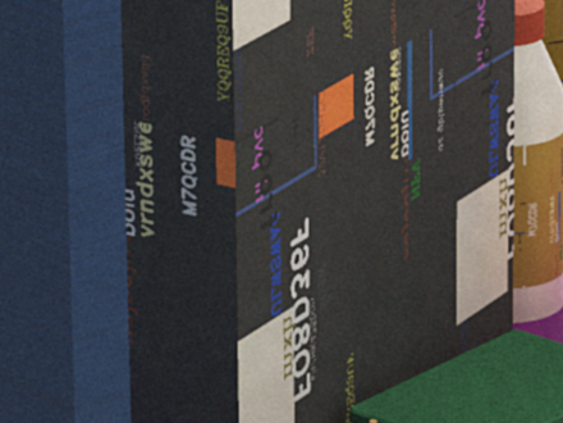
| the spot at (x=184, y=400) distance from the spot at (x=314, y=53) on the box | 0.14 m. |
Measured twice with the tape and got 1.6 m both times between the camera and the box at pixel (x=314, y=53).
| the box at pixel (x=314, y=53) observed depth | 1.6 m. |
